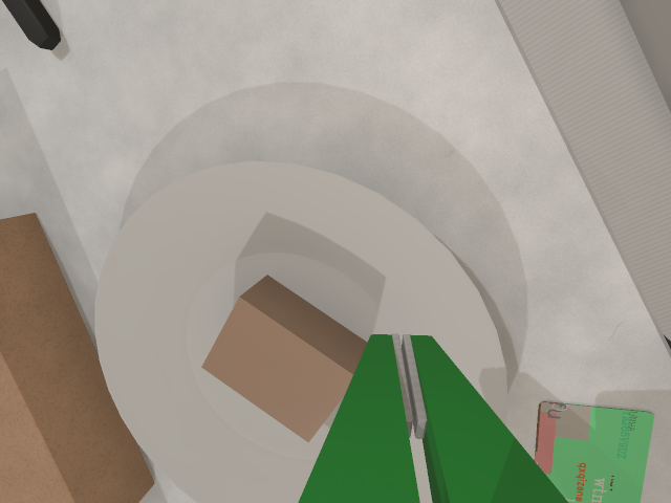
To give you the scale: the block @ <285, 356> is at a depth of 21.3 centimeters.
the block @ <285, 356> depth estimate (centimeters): 21.3
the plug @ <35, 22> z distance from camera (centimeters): 22.7
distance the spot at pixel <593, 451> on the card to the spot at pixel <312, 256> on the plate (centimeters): 18.7
